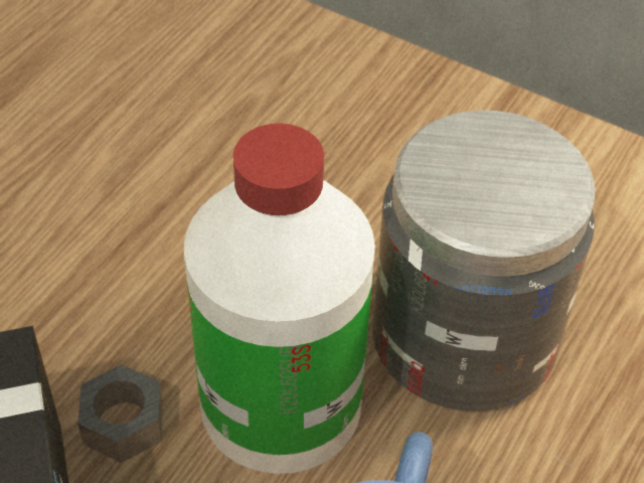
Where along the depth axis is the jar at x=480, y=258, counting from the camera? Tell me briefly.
Approximately 43 centimetres.
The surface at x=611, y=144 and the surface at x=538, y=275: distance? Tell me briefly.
19.4 centimetres or so.
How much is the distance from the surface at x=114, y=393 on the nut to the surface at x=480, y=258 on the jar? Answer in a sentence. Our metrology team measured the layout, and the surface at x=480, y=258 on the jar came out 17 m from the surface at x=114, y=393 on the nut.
Roughly 17 centimetres. The 17 m figure must have the wrong number or unit.
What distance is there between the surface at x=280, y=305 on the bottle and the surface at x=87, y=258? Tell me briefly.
Roughly 17.9 centimetres.
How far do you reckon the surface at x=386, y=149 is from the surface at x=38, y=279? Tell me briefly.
roughly 18.4 centimetres
